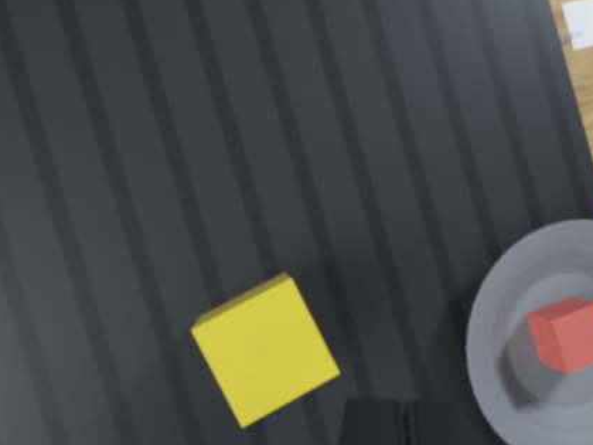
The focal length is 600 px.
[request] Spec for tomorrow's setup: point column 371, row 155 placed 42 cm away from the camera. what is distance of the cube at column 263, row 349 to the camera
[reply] 29.3 cm.
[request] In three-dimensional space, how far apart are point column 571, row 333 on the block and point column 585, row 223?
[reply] 6.7 cm.
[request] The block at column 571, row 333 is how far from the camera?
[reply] 32.3 cm.
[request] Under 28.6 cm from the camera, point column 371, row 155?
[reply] No.
